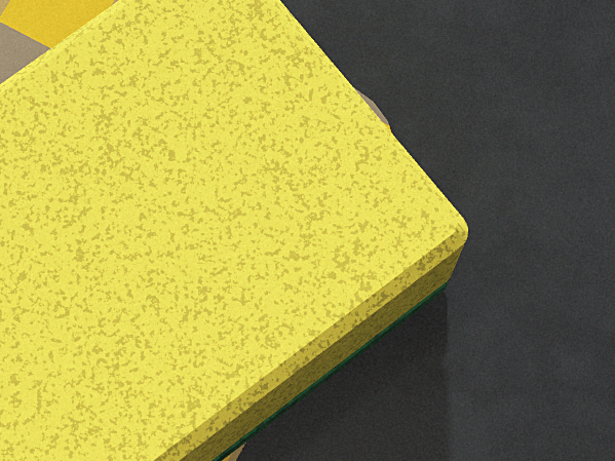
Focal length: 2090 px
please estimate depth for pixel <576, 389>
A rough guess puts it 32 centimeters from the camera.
around 33.9 centimeters
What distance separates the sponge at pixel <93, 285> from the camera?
around 30.9 centimeters
